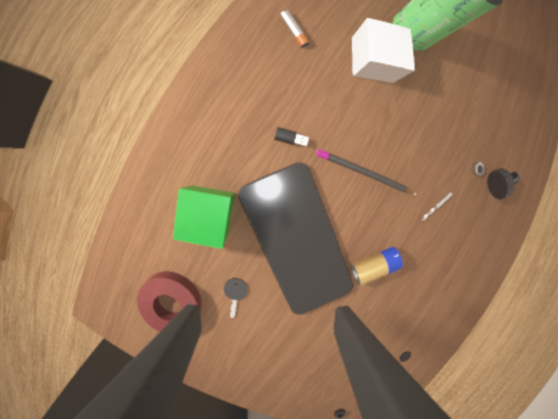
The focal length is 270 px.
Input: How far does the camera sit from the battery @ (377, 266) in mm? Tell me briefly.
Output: 253 millimeters from the camera.
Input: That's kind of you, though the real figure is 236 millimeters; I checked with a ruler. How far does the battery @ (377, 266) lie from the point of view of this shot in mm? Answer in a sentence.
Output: The stated value is 236 millimeters.
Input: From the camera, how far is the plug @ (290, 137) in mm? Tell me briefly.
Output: Depth: 225 millimeters.
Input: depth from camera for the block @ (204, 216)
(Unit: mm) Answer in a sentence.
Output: That's 199 millimeters.
